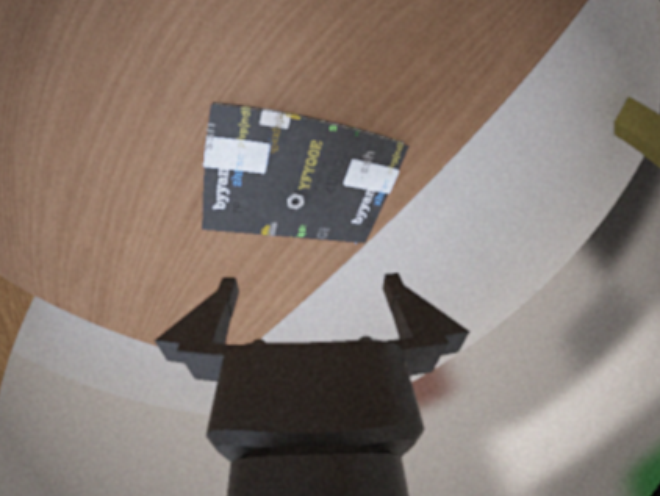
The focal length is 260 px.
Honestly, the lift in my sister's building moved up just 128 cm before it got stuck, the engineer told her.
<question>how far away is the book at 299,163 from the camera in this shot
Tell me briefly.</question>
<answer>25.5 cm.</answer>
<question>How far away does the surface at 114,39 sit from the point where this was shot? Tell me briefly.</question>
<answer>12.5 cm, roughly.</answer>
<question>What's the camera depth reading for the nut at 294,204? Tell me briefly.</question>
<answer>That's 28 cm.</answer>
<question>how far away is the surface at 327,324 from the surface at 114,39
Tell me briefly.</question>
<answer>approx 205.2 cm</answer>
